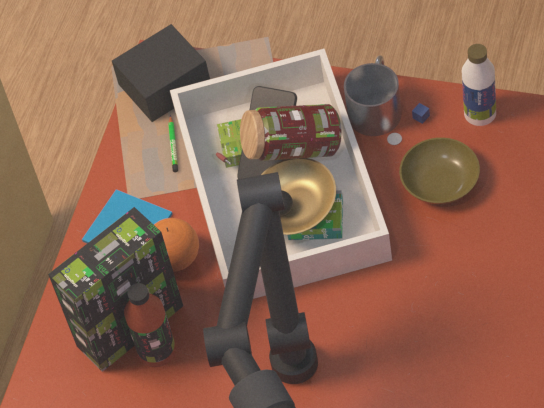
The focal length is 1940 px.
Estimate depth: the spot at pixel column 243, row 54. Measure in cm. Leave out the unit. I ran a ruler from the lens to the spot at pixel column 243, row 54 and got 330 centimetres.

330

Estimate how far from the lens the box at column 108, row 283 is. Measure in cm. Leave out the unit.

284

